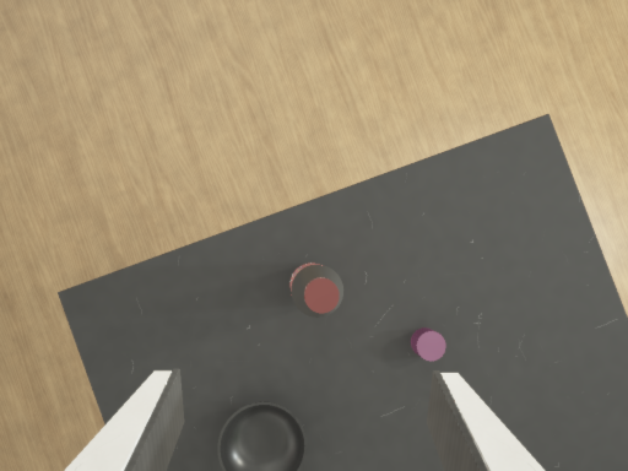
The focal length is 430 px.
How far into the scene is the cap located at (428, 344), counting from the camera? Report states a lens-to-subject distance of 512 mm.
512 mm
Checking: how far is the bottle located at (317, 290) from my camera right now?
about 372 mm
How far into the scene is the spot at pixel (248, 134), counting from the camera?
about 1251 mm
